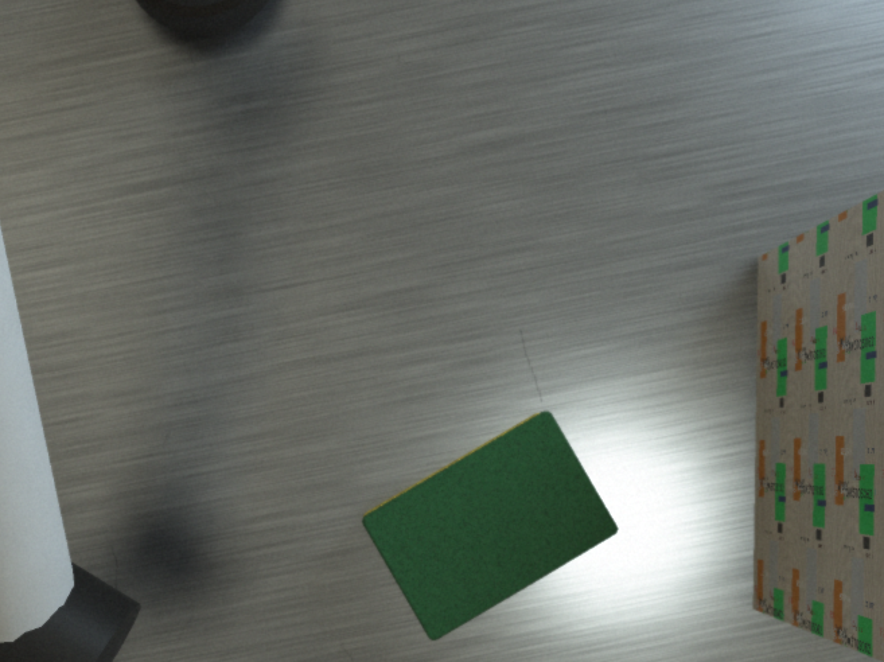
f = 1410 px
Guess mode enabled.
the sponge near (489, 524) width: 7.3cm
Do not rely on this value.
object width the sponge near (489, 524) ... 6.2cm
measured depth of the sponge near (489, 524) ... 61.1cm
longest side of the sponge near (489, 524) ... 9.4cm
